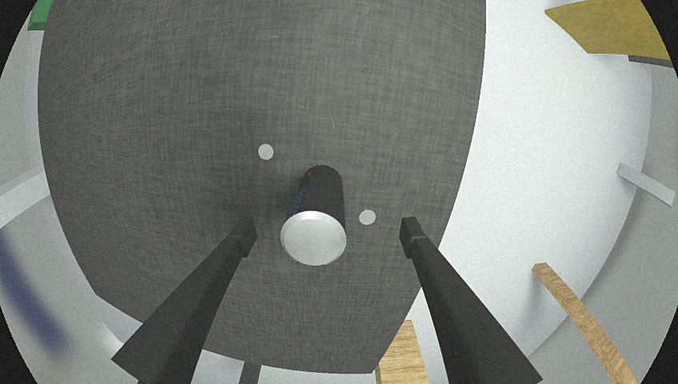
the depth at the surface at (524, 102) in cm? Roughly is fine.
Around 84 cm.
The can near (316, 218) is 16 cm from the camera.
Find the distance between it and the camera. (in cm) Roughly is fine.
16 cm.
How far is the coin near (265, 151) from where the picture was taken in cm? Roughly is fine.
Around 27 cm.
